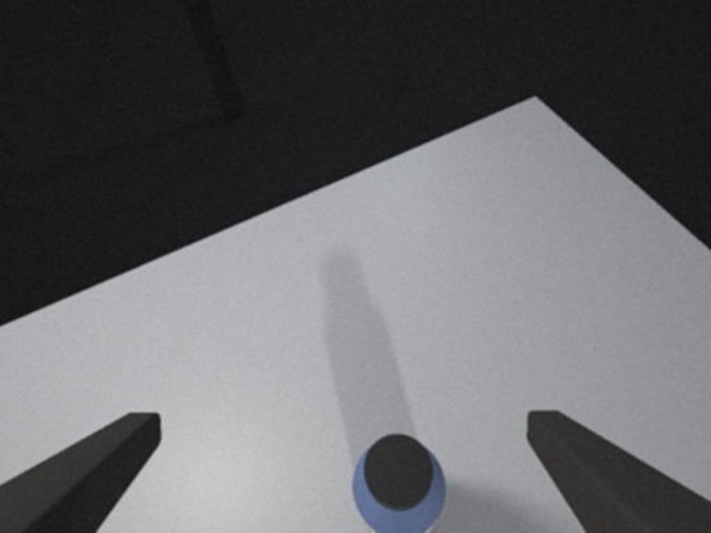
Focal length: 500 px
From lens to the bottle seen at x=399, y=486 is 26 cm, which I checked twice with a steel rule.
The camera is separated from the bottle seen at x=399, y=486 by 26 cm.
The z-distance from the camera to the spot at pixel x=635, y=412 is 43 cm.
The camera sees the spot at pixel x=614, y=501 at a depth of 11 cm.
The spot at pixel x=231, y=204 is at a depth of 172 cm.
